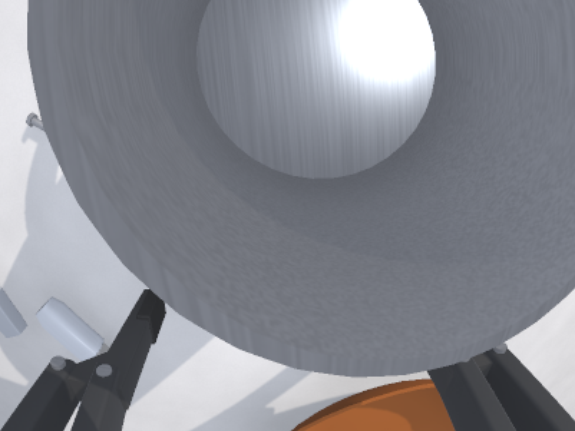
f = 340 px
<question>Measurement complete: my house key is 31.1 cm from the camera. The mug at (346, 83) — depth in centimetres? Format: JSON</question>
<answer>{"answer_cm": 9.9}</answer>
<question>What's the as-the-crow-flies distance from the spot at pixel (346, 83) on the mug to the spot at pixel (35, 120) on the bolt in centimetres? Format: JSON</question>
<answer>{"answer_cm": 10.8}</answer>
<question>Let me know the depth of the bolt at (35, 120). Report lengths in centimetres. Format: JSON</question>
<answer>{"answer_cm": 9.2}</answer>
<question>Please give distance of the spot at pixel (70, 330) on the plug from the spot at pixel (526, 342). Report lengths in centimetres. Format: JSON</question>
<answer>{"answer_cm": 25}</answer>
